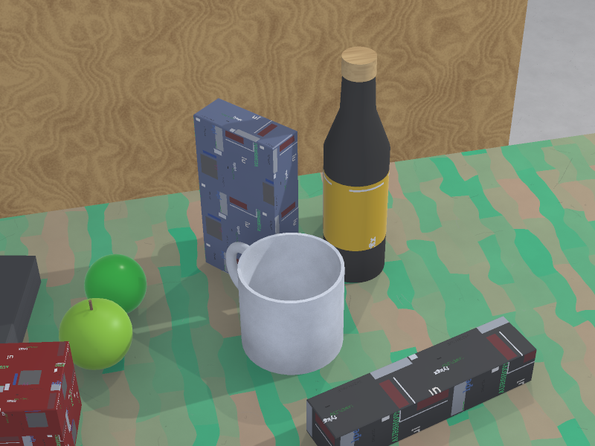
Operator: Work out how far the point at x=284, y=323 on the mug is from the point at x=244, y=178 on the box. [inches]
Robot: 5.4 inches
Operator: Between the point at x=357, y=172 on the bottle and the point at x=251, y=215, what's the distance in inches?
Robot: 4.1 inches
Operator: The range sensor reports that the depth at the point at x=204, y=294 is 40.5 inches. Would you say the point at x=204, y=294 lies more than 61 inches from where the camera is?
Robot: no
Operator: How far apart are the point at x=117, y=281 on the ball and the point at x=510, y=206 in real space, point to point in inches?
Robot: 16.5 inches
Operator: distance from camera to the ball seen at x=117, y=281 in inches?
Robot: 38.2 inches
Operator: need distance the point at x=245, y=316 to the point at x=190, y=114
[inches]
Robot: 21.5 inches
